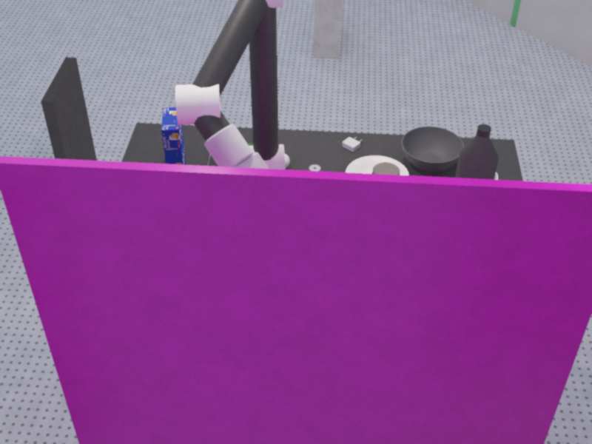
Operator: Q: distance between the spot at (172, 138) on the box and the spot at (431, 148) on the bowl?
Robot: 0.72 m.
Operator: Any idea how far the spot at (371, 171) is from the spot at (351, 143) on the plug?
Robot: 0.12 m.
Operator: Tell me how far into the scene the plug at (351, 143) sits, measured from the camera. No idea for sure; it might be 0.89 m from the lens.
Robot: 2.23 m.
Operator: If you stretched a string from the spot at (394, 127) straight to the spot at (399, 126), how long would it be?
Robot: 0.03 m.
